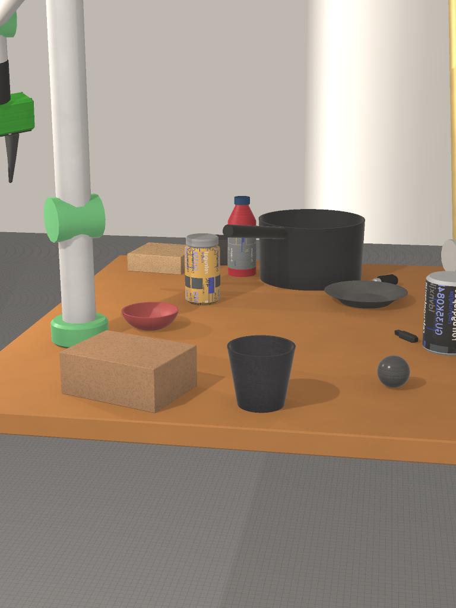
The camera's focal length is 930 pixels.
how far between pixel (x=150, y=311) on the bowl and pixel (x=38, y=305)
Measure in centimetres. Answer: About 325.5cm.
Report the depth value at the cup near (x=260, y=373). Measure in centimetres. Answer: I'd say 111.7cm.
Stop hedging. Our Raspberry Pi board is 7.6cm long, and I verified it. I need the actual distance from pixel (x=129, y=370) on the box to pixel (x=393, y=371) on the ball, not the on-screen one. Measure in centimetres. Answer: It's about 33.9cm.
